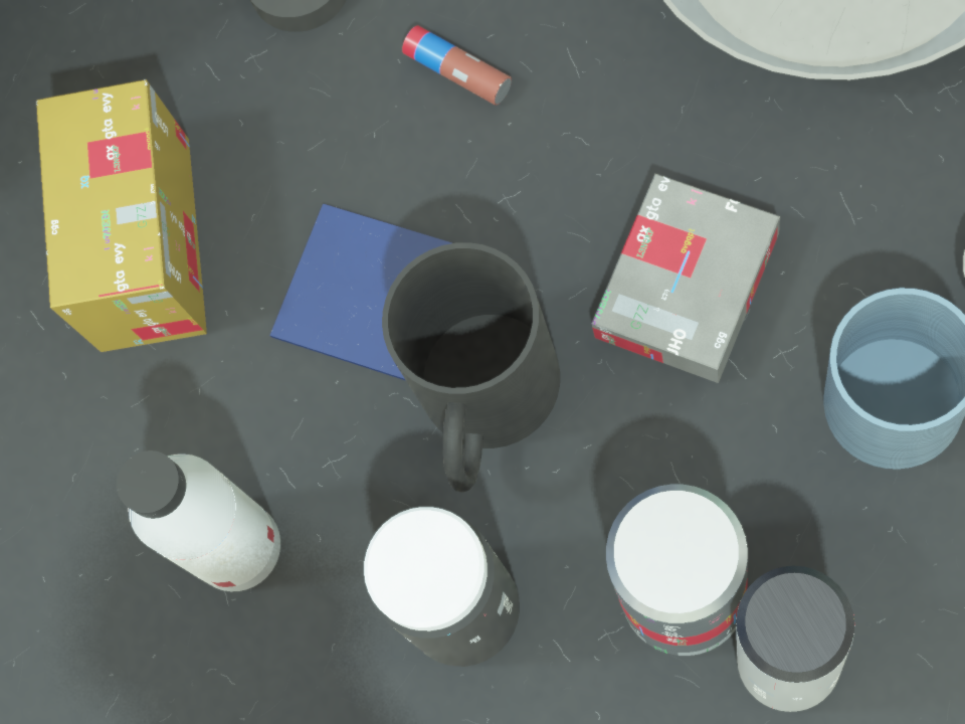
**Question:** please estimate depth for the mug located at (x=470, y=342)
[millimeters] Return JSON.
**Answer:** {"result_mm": 1041}

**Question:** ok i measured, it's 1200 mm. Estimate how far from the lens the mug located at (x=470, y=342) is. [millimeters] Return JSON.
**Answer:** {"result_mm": 1200}

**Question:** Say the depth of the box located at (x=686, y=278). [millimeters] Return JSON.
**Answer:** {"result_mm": 1164}

